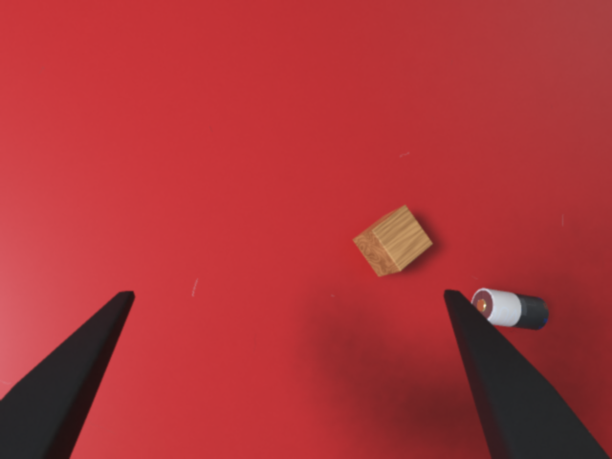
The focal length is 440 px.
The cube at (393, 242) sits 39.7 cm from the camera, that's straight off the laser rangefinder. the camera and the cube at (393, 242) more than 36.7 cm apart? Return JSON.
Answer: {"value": true}
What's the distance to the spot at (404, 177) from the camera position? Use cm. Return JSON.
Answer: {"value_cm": 46.9}
